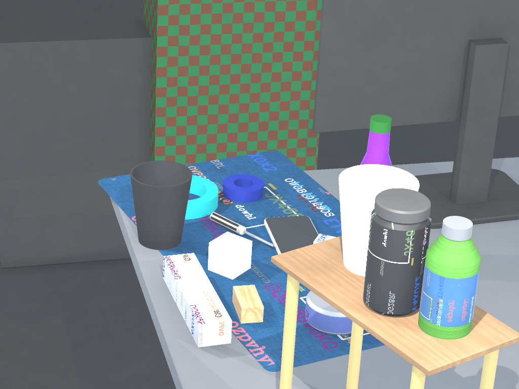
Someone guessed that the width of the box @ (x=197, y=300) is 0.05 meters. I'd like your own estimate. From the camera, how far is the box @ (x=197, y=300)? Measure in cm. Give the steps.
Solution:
True size ≈ 5.5 cm
Opposite edges: (179, 308), (215, 290)
Apparent size = √((215 - 179)² + (308 - 290)²) = 40 px
Focal length ≈ 1380 px
Distance from the camera = focal length × true size / apparent size = 1380 × 5.5 / 40 = 189.8 cm
